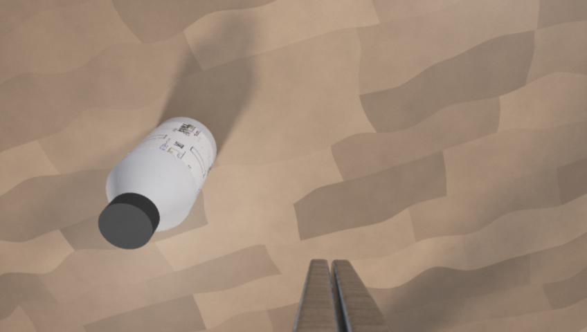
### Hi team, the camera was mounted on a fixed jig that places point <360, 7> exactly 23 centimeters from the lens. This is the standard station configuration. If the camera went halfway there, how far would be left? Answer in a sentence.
That would be 11.5 centimeters.

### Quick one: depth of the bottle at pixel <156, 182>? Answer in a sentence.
The camera sees the bottle at pixel <156, 182> at a depth of 18.3 centimeters.

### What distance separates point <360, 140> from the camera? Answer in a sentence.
In camera coordinates, point <360, 140> has a depth of 26.2 centimeters.

